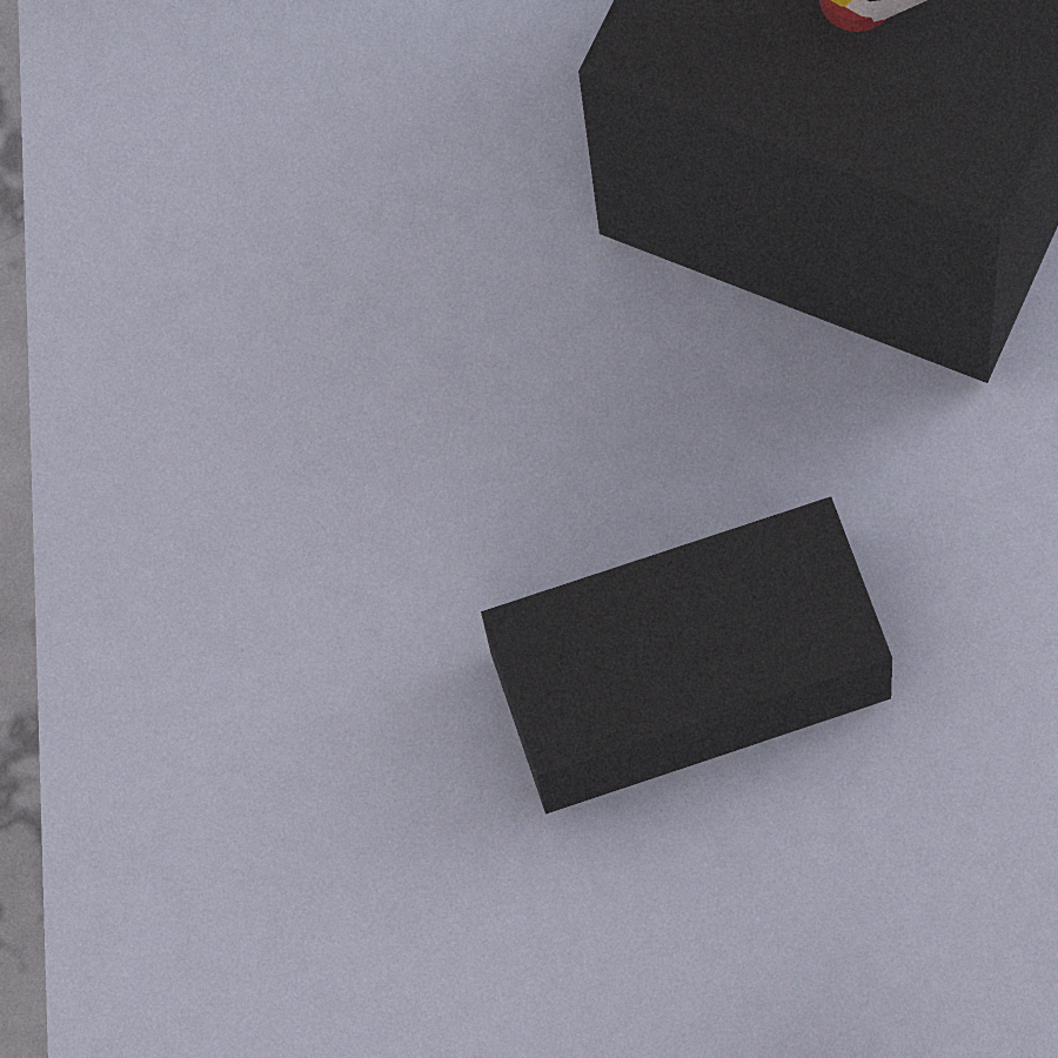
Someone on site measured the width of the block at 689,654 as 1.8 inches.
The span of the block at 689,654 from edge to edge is 1.8 inches.
